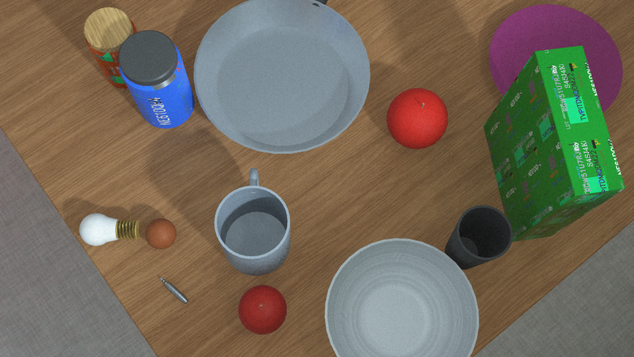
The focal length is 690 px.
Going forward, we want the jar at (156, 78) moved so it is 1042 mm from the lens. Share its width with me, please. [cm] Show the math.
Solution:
Distance from the camera ≈ 84.0 cm
Edge pixels: (130, 92), (183, 66)
Span in the image = √((183 − 130)² + (92 − 66)²) = 59 px
Real span = distance from the camera × span in the image / focal length = 84.0 × 59 / 690 = 7.2 cm
